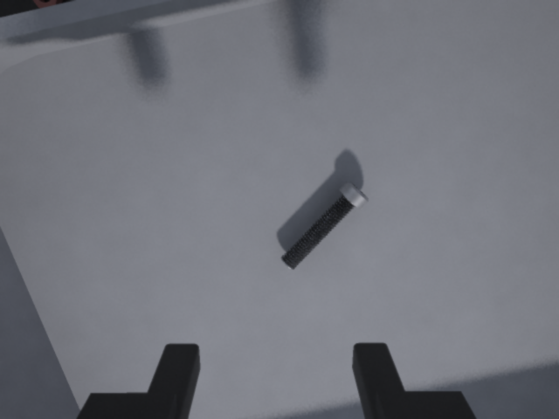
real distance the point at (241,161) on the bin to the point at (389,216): 3 in.
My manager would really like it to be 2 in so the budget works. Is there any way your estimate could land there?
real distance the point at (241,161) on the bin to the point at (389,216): 3 in.
